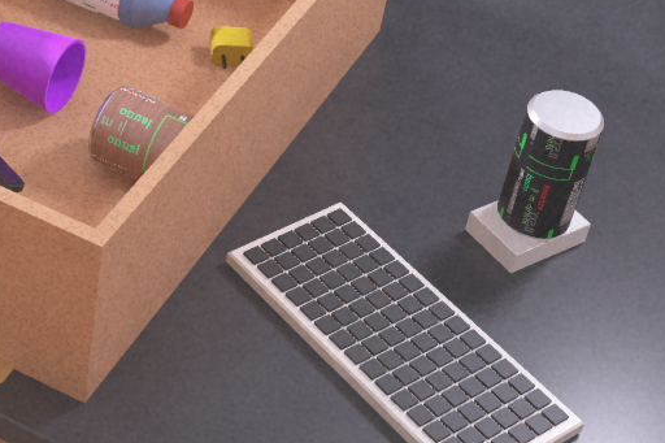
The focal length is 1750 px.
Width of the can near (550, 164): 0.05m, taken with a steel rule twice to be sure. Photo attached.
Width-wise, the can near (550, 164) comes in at 0.05m.
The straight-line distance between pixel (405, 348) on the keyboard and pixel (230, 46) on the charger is 0.31m.
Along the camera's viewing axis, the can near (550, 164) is 1.17m out.
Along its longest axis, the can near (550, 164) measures 0.1m.
